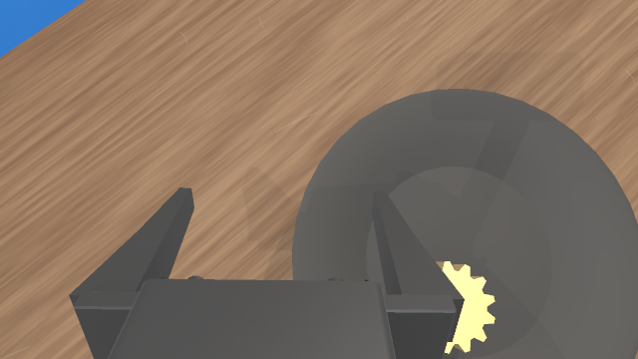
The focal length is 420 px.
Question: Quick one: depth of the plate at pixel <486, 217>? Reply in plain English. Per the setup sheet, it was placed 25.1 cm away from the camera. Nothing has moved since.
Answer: The range from the camera to the plate at pixel <486, 217> is 25.1 cm.

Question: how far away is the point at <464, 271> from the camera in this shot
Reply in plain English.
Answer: The point at <464, 271> sits 21.6 cm from the camera.

